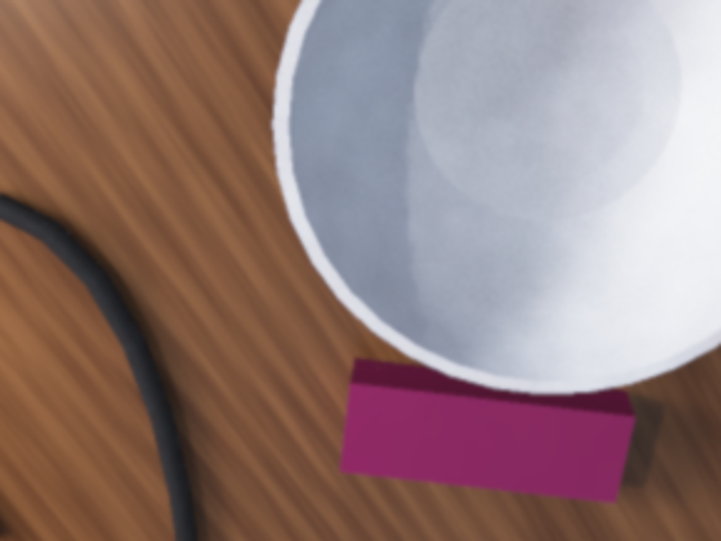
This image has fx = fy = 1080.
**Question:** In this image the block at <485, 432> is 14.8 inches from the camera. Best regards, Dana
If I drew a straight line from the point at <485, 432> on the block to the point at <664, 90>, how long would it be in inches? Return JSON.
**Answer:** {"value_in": 5.2}

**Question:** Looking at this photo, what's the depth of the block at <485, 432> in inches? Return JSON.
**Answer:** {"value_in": 14.8}

